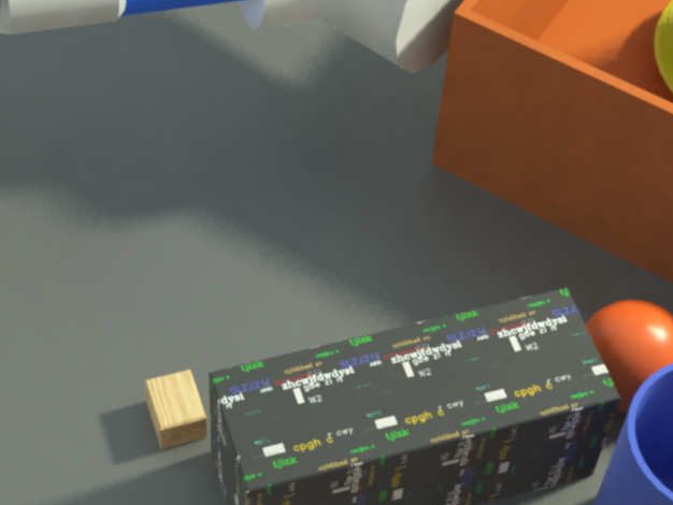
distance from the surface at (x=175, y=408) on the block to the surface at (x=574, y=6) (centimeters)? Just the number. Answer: 38.1
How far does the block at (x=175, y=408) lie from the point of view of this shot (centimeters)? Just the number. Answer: 81.2
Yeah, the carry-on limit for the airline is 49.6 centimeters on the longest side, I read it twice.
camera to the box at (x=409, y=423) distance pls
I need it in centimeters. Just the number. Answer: 75
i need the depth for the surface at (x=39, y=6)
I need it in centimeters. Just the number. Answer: 79
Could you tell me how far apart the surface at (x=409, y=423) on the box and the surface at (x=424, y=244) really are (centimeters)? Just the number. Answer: 17.7
